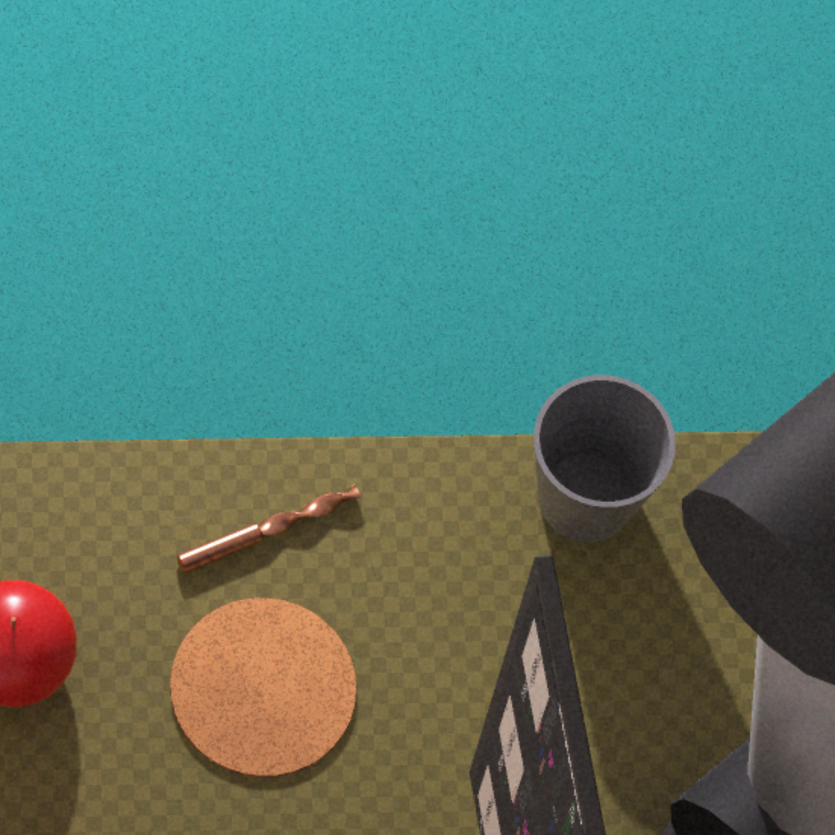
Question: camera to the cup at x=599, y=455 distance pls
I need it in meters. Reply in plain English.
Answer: Approximately 2.41m.

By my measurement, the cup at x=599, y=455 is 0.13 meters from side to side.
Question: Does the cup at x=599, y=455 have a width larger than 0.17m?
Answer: No.

